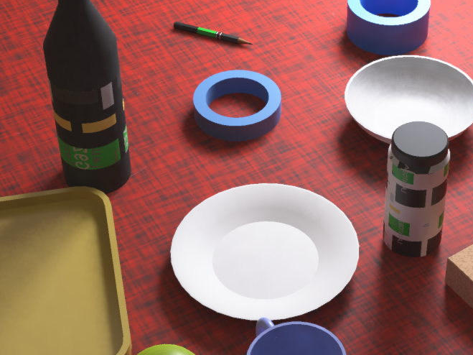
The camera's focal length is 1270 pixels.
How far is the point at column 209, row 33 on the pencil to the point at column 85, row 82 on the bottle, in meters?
around 0.35 m
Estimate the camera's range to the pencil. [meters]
around 1.65 m
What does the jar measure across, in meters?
around 0.06 m
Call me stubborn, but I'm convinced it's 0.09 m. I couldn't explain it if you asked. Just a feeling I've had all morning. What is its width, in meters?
around 0.06 m
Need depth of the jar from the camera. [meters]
around 1.29 m
